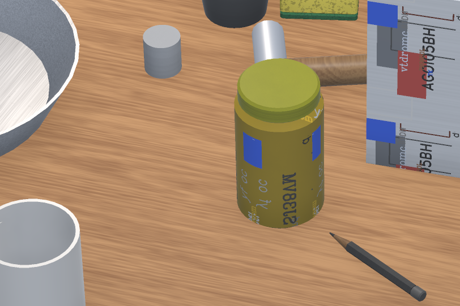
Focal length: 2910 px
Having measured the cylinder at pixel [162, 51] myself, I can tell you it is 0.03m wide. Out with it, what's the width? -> 0.03m
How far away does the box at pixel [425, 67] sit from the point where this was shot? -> 2.24m
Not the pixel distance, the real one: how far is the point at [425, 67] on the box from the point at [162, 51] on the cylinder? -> 0.25m
